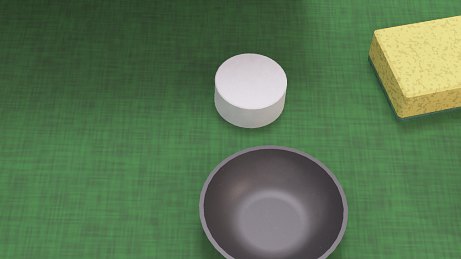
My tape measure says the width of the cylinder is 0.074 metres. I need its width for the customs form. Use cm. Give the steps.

Actual size = 7.4 cm (given)
There's nothing to calculate: the width is 7.4 cm.
